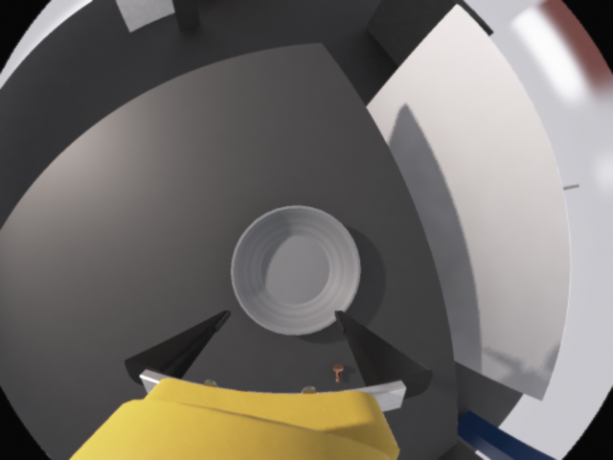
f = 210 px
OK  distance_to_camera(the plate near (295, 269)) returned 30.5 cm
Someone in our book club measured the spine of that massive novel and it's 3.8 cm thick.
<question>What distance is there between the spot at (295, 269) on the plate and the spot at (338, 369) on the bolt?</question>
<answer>It comes to 18.4 cm.</answer>
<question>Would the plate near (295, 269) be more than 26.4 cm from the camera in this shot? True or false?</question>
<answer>true</answer>
